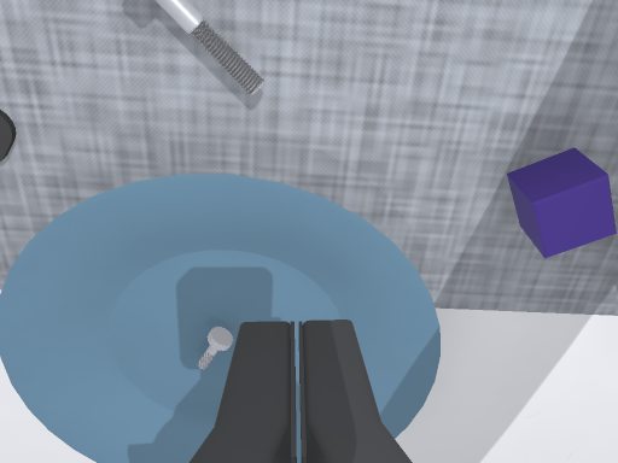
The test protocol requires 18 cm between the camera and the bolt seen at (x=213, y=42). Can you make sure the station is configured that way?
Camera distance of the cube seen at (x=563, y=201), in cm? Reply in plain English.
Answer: In camera coordinates, the cube seen at (x=563, y=201) has a depth of 18.8 cm.
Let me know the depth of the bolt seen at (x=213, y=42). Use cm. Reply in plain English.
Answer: Seen from the camera, the bolt seen at (x=213, y=42) lies at a depth of 17.1 cm.
